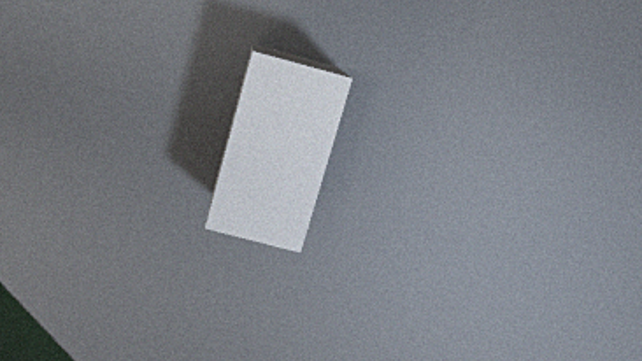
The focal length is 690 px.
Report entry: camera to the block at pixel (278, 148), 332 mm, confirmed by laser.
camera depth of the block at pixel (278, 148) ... 332 mm
